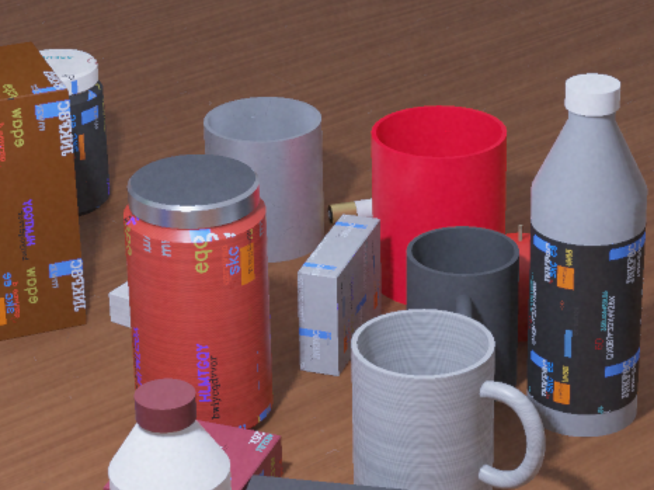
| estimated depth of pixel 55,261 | 136.4 centimetres |
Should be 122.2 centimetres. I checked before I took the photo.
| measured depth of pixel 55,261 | 122.2 centimetres |
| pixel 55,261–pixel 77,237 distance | 1.9 centimetres |
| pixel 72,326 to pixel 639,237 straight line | 34.7 centimetres |
